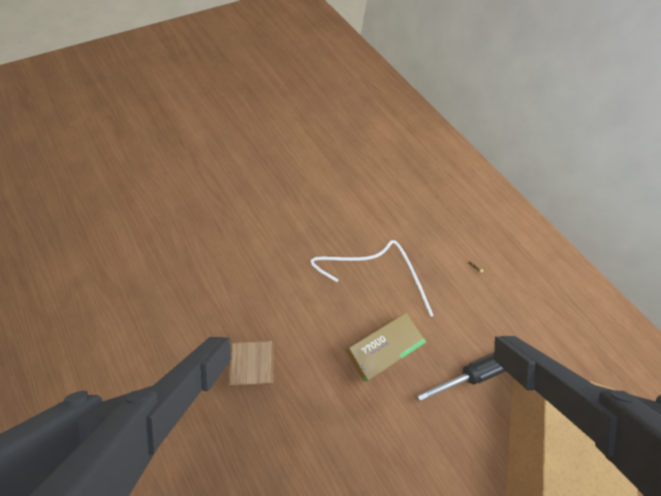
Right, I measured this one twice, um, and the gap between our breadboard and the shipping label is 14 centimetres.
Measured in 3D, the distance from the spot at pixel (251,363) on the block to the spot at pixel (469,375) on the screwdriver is 24 centimetres.
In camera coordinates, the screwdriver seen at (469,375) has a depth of 35 centimetres.
